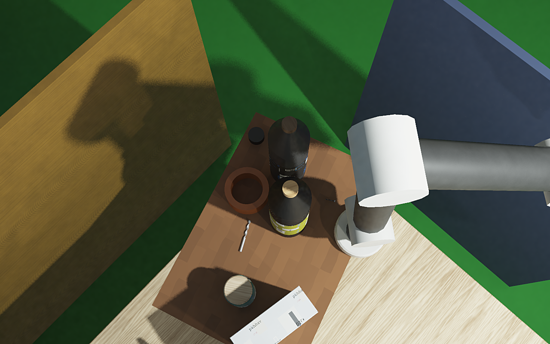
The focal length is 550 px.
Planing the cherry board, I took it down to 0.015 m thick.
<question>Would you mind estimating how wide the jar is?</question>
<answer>Something like 0.071 m.</answer>
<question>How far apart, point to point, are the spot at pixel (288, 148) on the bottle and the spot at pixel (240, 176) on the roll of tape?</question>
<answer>Approximately 0.252 m.</answer>
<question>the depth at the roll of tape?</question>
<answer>The depth is 1.317 m.</answer>
